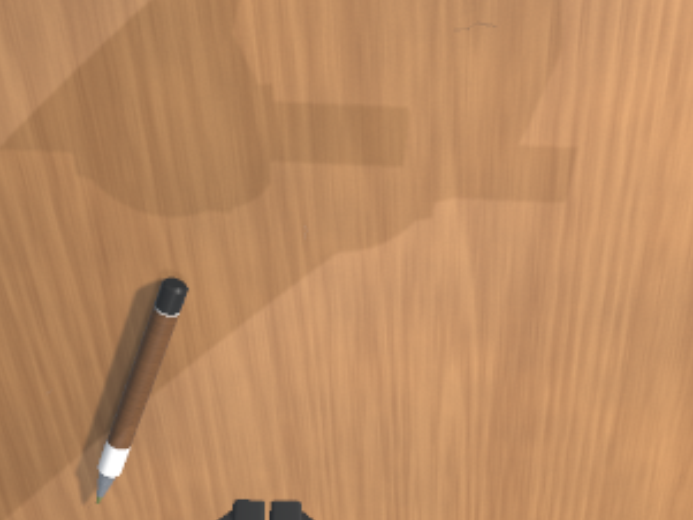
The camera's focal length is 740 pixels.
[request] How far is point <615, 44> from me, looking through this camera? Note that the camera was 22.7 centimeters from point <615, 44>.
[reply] 22.7 centimeters.
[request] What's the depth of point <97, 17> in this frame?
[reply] 21.5 centimeters.
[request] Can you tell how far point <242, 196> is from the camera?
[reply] 23.9 centimeters.
